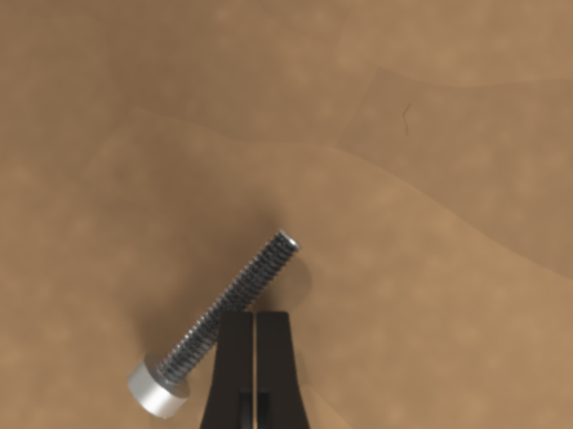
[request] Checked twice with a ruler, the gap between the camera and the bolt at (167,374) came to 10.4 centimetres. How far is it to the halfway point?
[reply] 5.2 centimetres
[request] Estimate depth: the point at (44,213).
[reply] 14.3 centimetres
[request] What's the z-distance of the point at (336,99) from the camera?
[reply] 11.8 centimetres
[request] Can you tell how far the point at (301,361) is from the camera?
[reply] 10.3 centimetres
